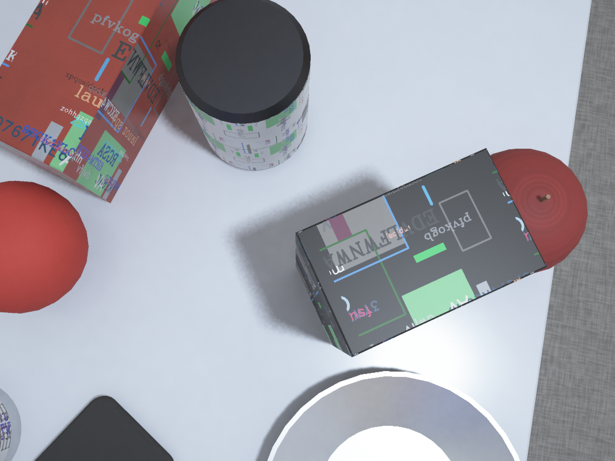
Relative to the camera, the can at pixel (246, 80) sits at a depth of 0.327 m.
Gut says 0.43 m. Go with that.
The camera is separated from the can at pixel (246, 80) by 0.327 m.
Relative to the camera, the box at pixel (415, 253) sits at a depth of 0.268 m.
